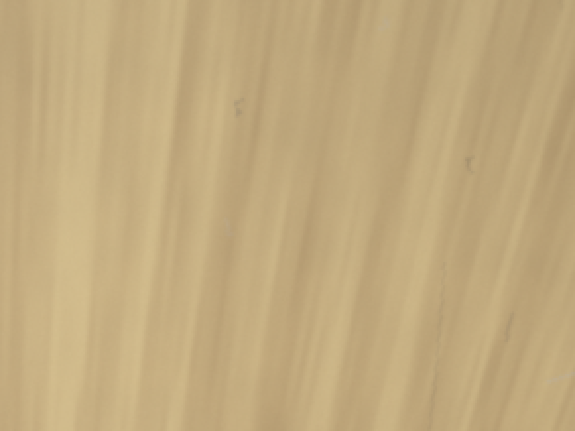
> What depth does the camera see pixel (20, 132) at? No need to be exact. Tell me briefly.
Somewhere near 15cm.
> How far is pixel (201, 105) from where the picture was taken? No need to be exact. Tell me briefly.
That's 16cm.
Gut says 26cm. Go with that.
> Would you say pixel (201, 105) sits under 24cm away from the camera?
yes
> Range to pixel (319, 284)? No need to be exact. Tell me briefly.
I'd estimate 17cm.
